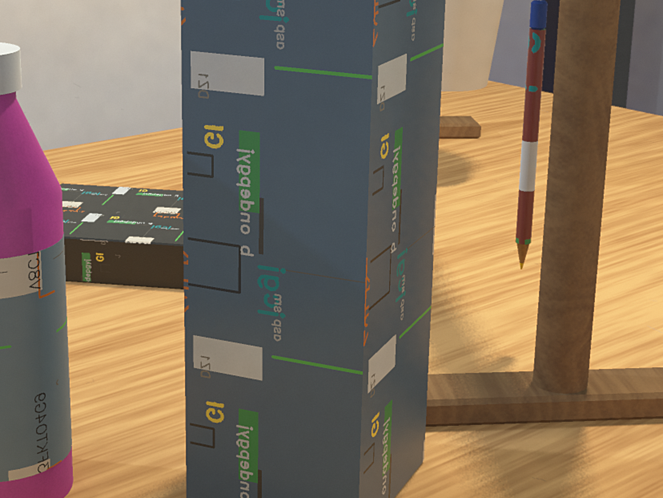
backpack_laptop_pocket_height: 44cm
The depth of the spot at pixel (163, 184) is 91.1cm.
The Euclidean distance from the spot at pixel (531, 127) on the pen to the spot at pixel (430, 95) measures 14.4cm.
